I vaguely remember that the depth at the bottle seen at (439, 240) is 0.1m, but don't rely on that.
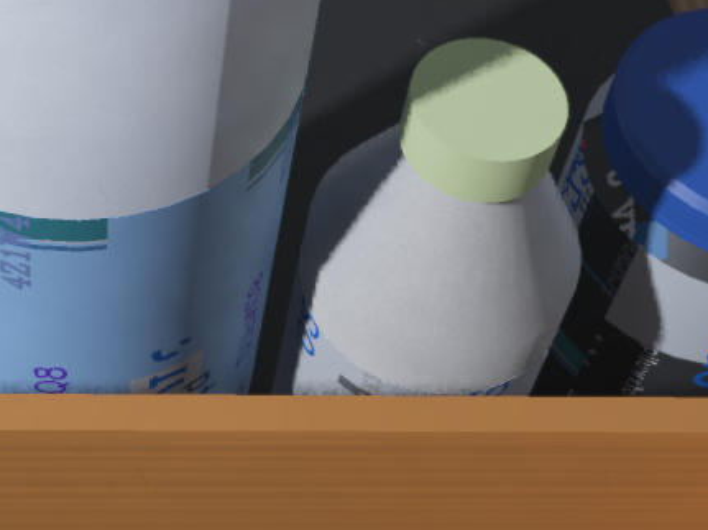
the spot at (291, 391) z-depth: 0.384m
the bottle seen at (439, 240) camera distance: 0.326m
